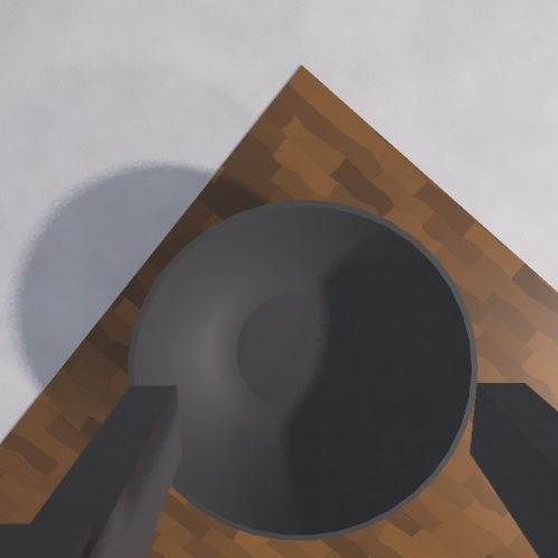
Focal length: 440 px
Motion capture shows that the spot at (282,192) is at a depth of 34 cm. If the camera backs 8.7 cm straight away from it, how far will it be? Going by the figure you gave, it's 42.7 cm.
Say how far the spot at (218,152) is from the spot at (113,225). 9.7 cm
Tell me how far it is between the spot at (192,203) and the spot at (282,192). I get 6.9 cm.
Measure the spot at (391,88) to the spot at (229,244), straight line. Straight line: 17.3 cm.
